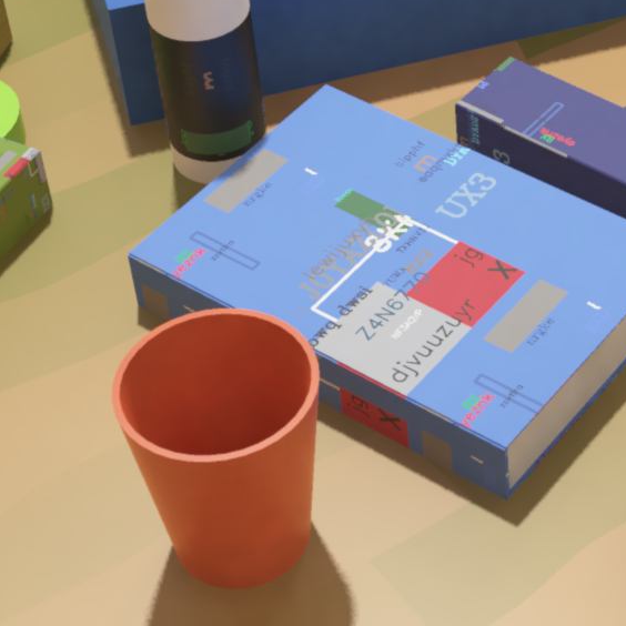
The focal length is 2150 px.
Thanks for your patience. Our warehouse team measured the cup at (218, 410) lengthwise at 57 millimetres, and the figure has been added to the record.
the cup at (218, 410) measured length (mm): 57
